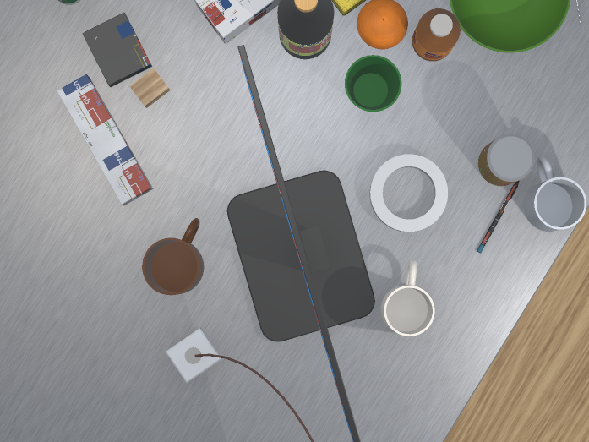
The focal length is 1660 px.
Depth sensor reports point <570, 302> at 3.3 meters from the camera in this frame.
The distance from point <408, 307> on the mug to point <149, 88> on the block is 0.48 meters.
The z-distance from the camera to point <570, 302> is 3.3 meters.
